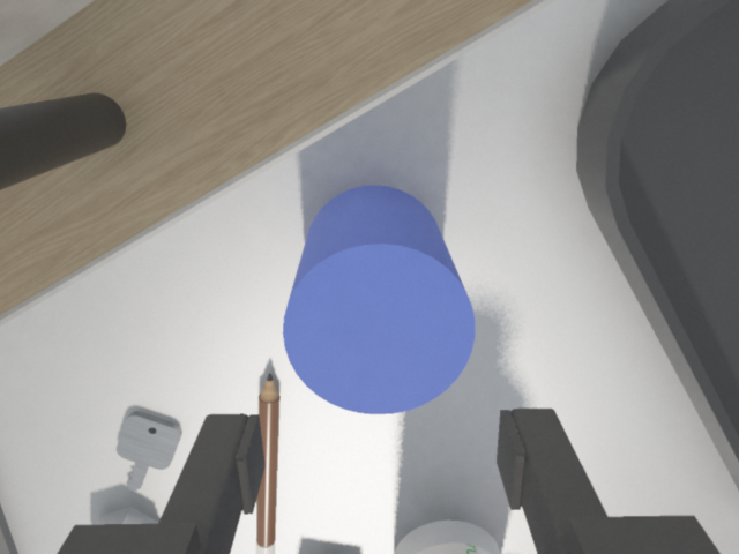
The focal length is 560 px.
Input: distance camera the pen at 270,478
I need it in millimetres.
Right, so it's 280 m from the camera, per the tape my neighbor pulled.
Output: I think there's been a mix-up: it looks like 275 mm, not 280 m.
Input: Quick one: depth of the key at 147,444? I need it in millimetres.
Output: 273 mm
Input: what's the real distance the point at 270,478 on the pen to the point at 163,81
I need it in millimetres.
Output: 828 mm
